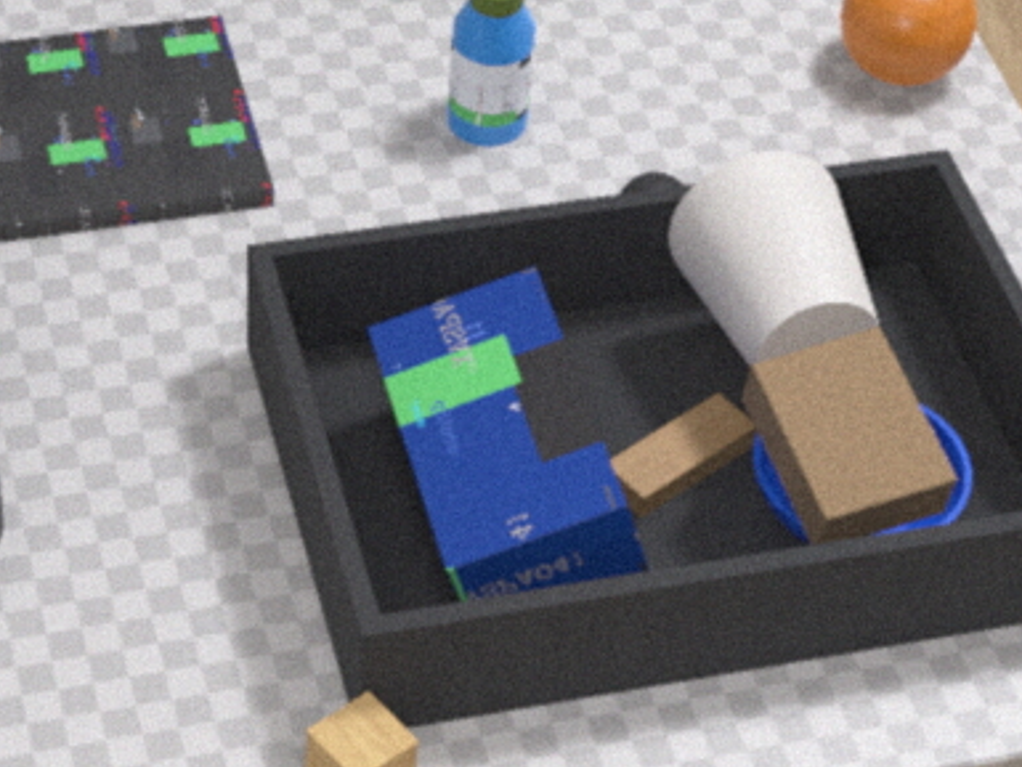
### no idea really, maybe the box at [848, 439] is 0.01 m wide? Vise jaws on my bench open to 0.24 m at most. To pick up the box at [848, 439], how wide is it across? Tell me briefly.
Close to 0.08 m.

